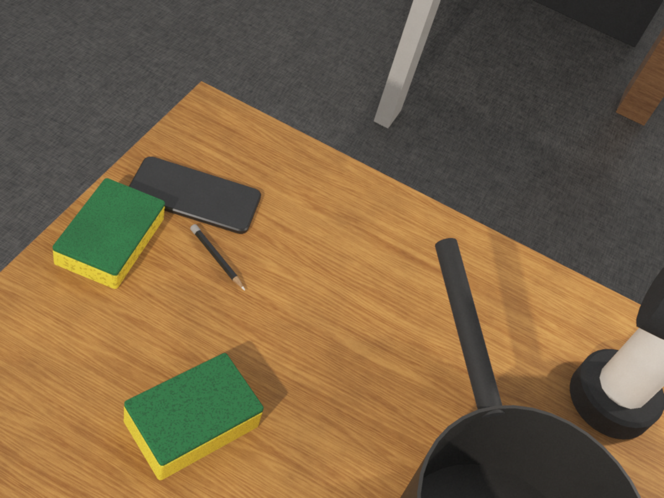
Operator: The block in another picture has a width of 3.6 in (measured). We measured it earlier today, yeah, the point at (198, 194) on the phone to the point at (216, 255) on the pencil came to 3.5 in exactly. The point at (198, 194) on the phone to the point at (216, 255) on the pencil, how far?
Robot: 3.5 in
